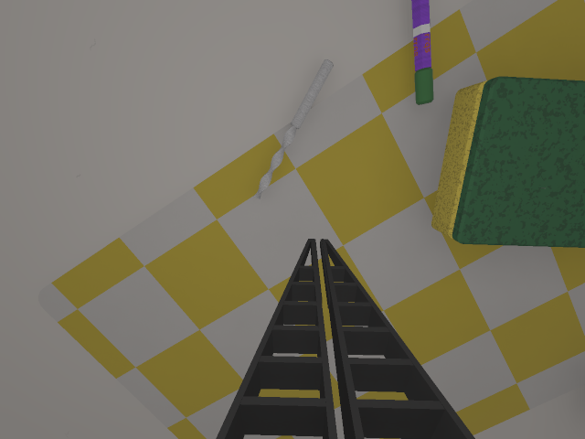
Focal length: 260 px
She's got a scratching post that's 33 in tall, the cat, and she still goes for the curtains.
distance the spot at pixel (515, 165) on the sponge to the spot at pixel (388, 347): 3.9 in
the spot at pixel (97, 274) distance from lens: 5.9 in
